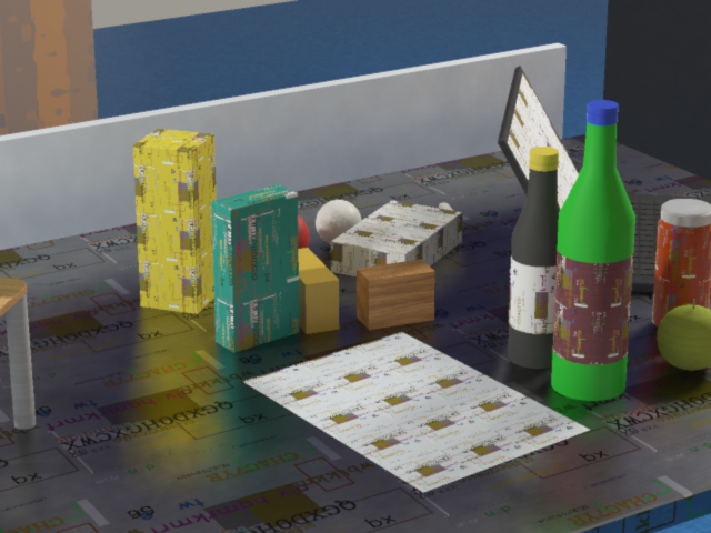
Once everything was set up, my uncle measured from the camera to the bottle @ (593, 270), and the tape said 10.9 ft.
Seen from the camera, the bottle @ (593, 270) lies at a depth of 10.9 ft.
